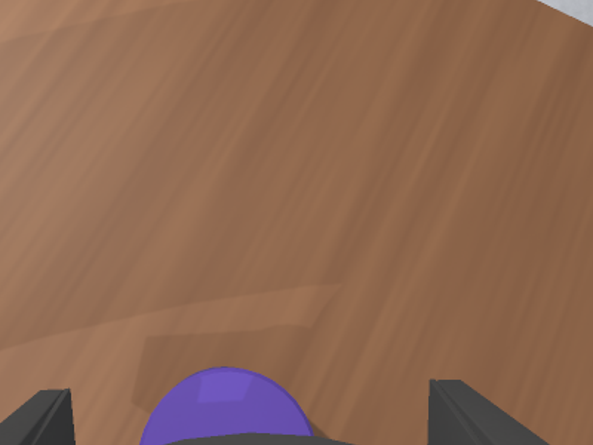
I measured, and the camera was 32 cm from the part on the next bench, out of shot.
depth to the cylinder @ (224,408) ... 11.9 cm
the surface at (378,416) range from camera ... 15.5 cm
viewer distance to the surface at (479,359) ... 16.4 cm
